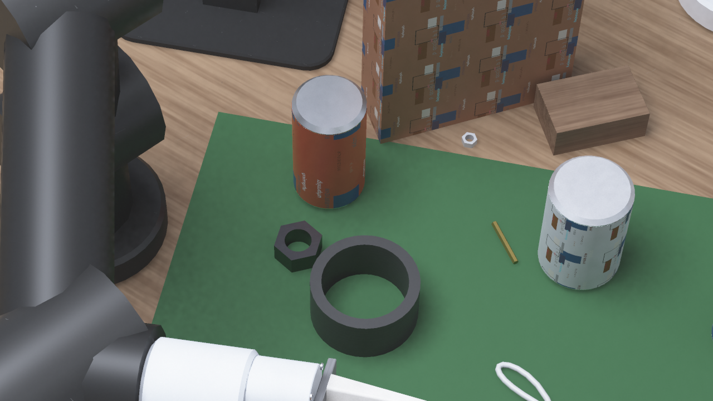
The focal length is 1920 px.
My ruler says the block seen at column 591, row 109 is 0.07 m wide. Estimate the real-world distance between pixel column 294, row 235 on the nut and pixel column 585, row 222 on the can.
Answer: I get 0.28 m.
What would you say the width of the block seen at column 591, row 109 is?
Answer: No need to estimate: it's 0.07 m.
